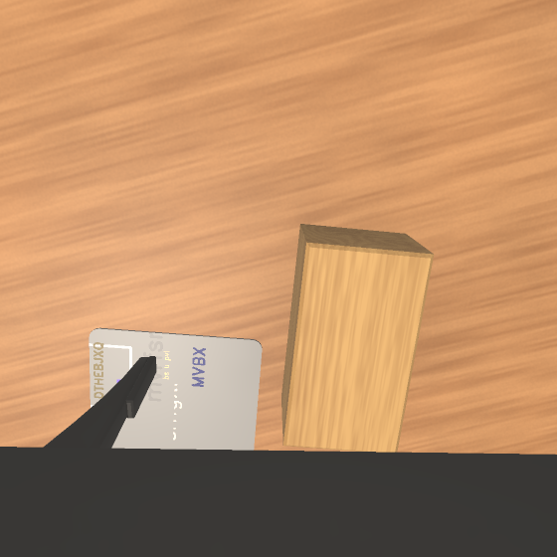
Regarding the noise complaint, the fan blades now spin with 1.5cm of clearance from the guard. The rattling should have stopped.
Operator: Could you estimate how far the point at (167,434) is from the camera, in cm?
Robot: ~16.6cm
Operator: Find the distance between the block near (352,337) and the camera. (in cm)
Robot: ~12.8cm
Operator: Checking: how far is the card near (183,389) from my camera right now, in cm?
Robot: ~16.2cm
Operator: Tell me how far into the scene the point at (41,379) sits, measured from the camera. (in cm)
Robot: ~16.1cm
